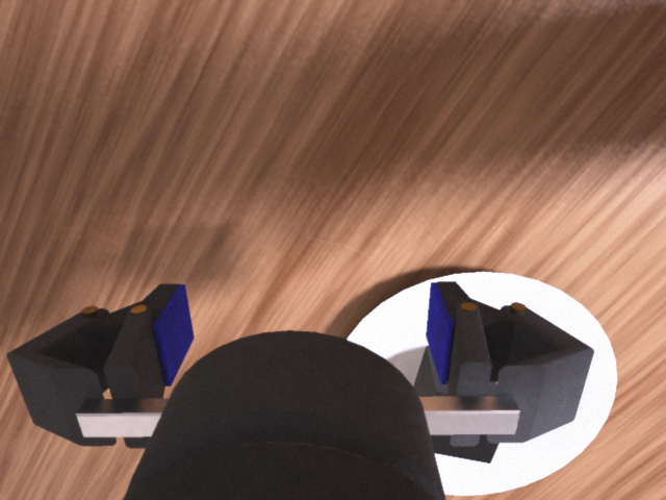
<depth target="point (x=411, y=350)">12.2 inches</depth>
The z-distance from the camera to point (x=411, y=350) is 12.2 inches.
